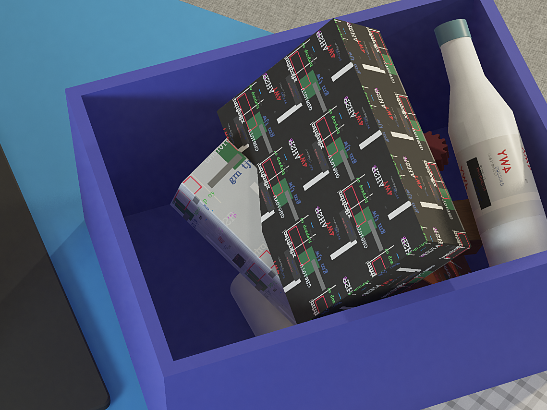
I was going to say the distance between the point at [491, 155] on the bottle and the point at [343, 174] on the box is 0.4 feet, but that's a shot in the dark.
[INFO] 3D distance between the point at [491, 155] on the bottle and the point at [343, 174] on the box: 0.5 feet
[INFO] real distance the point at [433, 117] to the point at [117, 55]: 1.1 feet
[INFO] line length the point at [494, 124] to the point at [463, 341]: 0.6 feet
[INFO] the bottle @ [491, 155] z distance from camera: 5 feet
